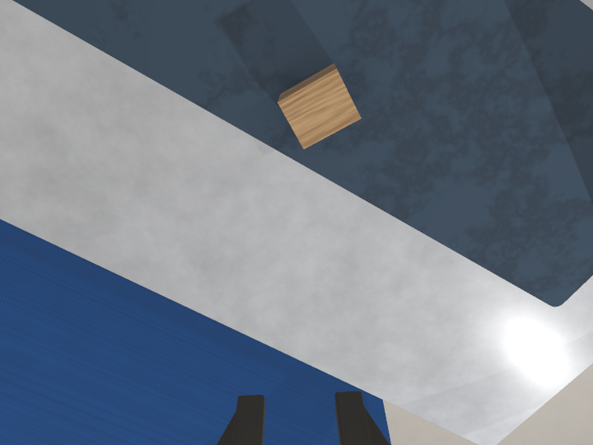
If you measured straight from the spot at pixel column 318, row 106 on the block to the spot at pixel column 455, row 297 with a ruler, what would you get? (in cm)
Around 29 cm.
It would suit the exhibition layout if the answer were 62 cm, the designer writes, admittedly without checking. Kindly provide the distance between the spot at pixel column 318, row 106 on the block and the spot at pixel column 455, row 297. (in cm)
Around 29 cm.
